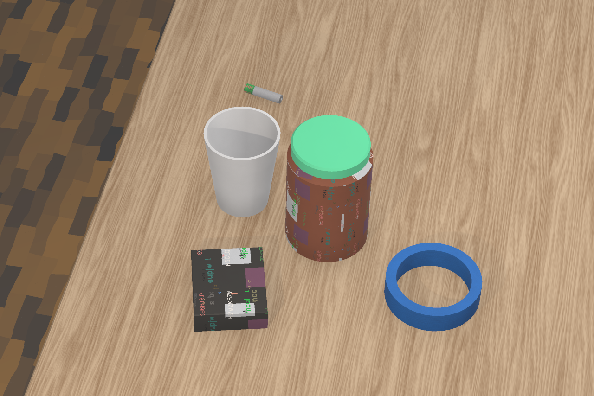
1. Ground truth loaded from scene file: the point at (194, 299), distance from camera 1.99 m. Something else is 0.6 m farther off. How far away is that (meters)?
2.59 m
